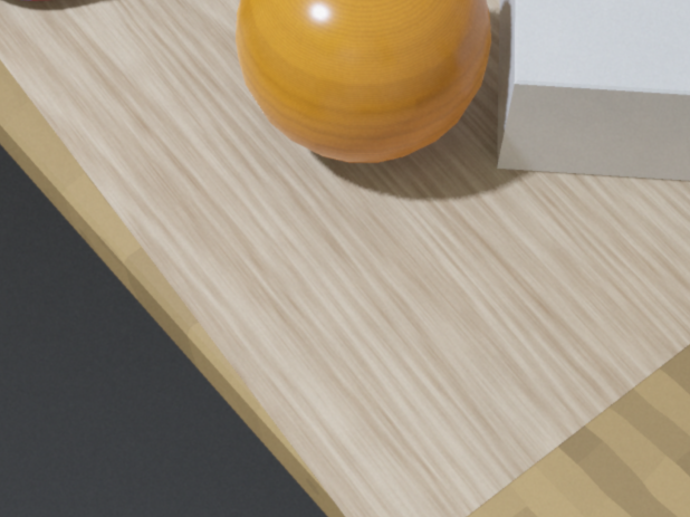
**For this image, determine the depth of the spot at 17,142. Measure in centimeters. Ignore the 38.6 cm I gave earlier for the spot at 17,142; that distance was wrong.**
Maybe 37.6 cm.

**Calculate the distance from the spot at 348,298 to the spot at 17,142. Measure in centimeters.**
I'd say 12.3 cm.

